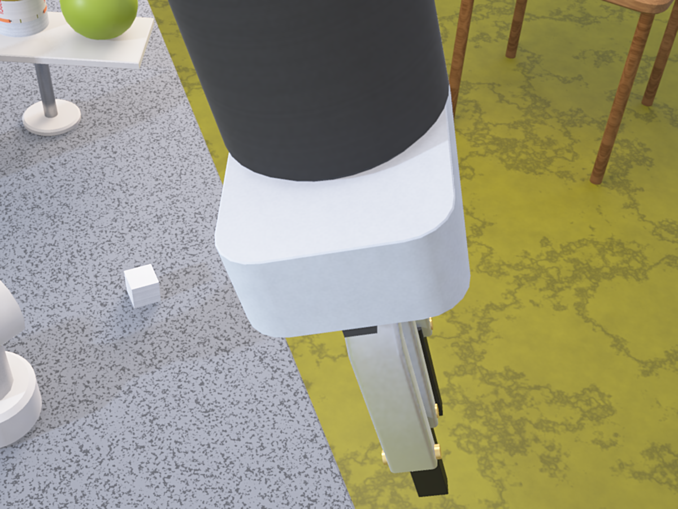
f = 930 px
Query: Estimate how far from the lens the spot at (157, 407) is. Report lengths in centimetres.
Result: Looks like 70.7 cm.
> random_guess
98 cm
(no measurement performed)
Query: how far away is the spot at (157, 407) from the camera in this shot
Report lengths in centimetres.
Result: Maybe 70.7 cm.
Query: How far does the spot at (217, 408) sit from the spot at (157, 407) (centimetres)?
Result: It comes to 4.5 cm.
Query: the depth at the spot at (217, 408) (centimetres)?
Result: Roughly 70.9 cm from the viewpoint.
